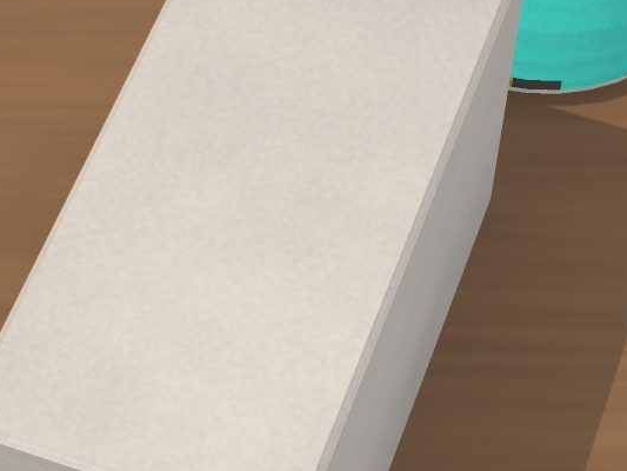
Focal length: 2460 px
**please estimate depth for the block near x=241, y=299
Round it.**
28 cm

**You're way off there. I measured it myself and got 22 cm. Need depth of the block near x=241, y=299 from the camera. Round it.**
22 cm

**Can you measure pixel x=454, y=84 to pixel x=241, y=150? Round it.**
2 cm

